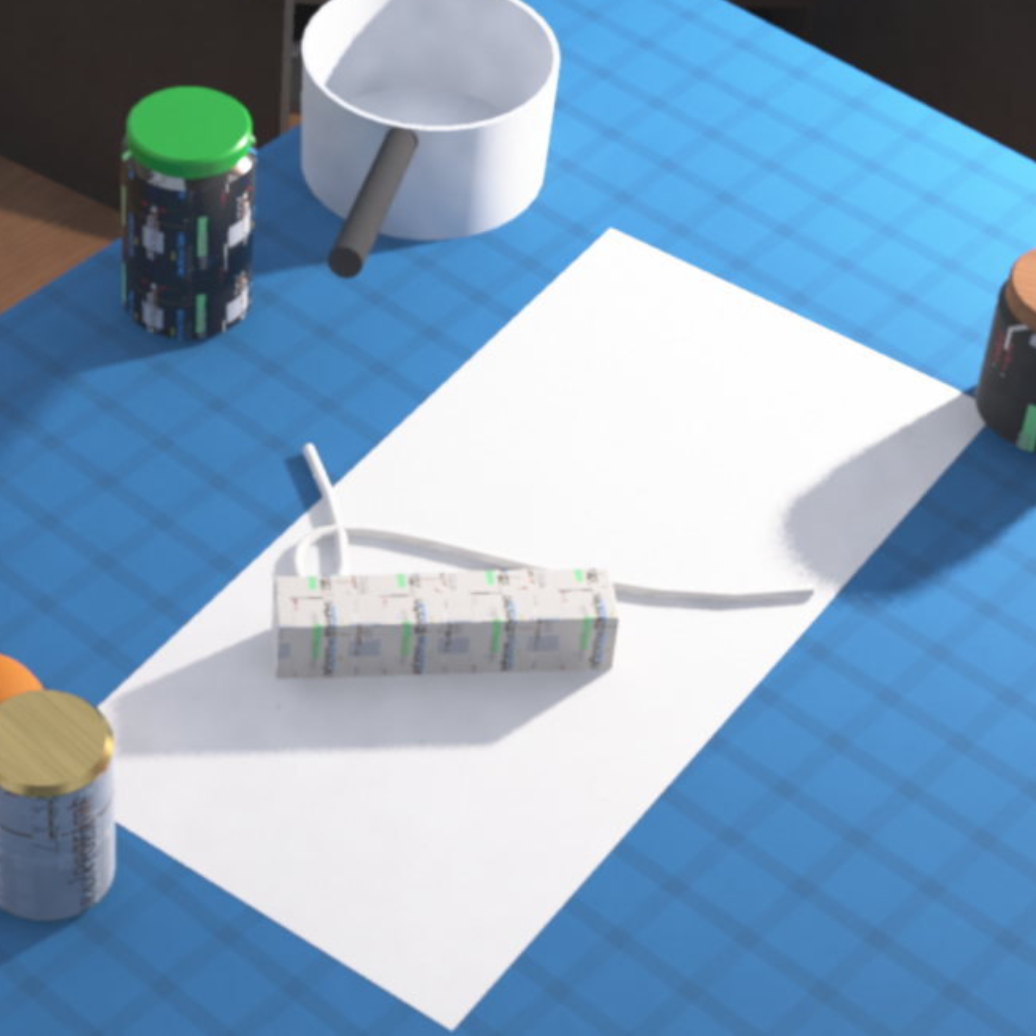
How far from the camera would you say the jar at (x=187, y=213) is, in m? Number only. 2.02
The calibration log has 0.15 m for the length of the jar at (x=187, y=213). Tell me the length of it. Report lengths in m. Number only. 0.15
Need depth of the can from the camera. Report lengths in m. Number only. 1.55
